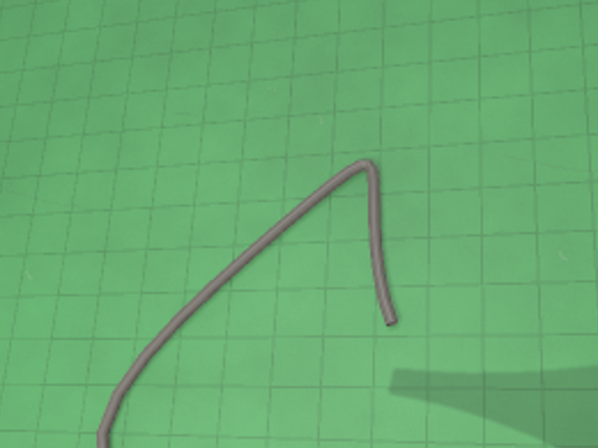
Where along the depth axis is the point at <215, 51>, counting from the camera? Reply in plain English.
Roughly 32.8 cm.

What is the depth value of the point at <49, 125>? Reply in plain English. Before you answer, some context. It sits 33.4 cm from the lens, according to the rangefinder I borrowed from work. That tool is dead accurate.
The camera is 33.4 cm from the point at <49, 125>.

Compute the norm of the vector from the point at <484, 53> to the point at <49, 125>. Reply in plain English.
20.4 cm

